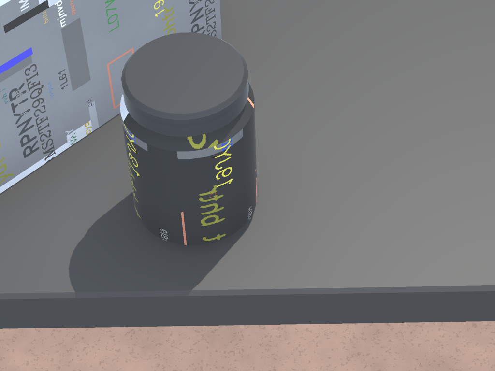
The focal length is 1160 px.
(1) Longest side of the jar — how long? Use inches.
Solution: 4.2 inches
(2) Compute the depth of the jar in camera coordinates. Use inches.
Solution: 21 inches
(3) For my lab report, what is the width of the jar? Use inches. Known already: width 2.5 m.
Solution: About 2.5 inches, going by the photo. Is 2.5 m a typo?
